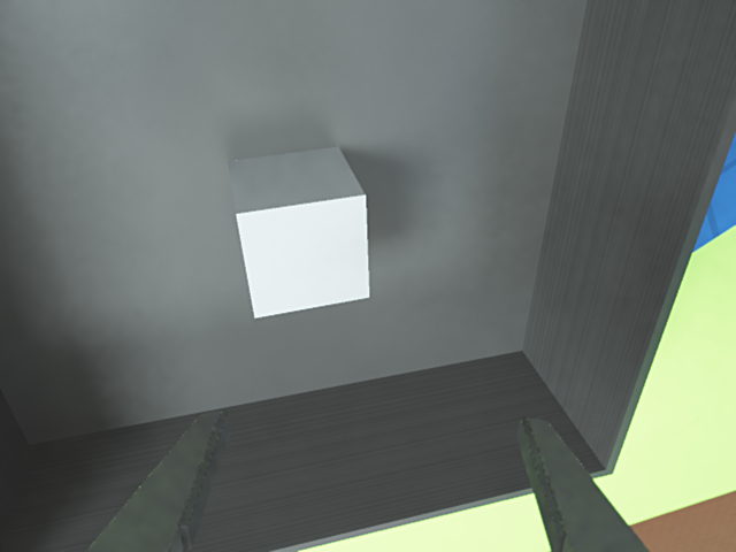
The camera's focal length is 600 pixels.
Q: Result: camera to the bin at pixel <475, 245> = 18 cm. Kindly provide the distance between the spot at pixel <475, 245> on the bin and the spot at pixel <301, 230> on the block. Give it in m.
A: Roughly 0.069m
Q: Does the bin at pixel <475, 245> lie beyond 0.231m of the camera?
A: No
